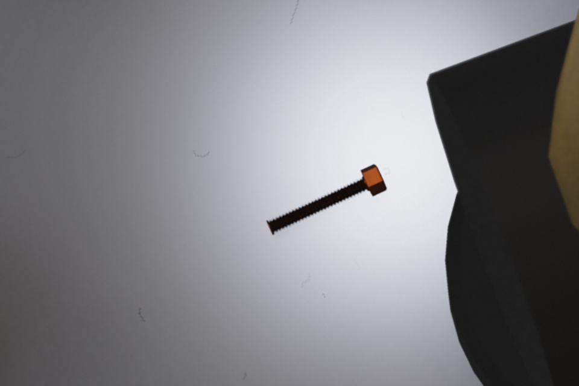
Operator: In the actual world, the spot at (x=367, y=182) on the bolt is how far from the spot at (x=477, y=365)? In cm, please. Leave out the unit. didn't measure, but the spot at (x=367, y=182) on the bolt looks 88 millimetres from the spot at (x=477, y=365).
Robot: 6.9
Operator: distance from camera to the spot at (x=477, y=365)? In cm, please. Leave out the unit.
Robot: 43.5
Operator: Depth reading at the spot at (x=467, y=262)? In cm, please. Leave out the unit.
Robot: 43.8
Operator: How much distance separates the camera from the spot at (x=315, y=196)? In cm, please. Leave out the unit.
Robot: 48.4
